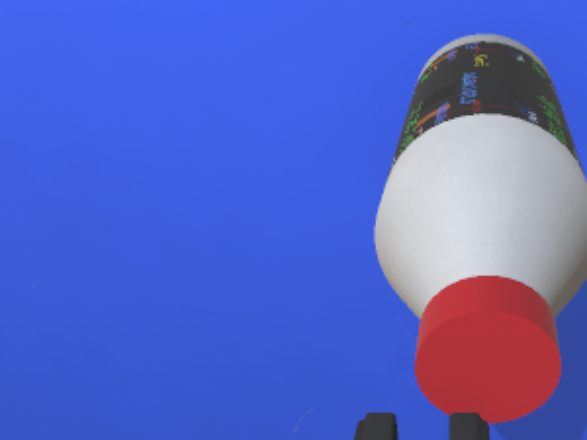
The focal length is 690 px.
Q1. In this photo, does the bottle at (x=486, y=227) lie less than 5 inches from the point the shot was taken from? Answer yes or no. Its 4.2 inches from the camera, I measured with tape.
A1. Yes

